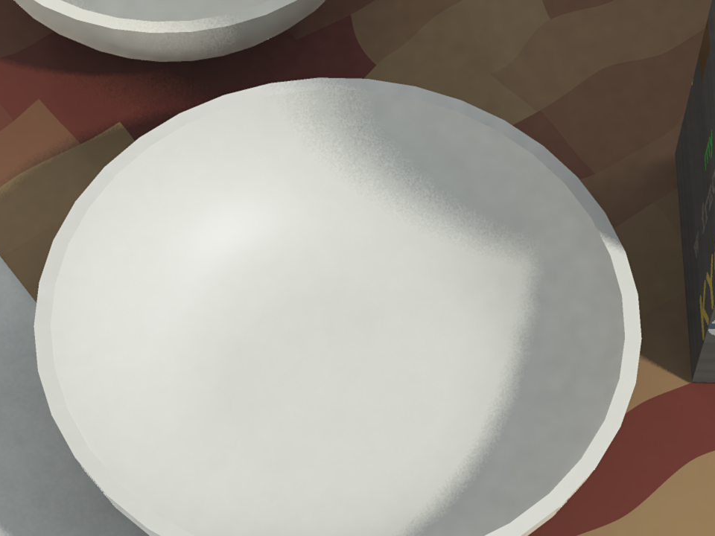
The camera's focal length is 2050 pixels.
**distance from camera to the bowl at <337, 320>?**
Approximately 40.6 cm.

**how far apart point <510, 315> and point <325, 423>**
Looks like 4.3 cm.

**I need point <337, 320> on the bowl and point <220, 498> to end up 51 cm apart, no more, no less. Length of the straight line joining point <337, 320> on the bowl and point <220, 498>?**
I get 4.7 cm.

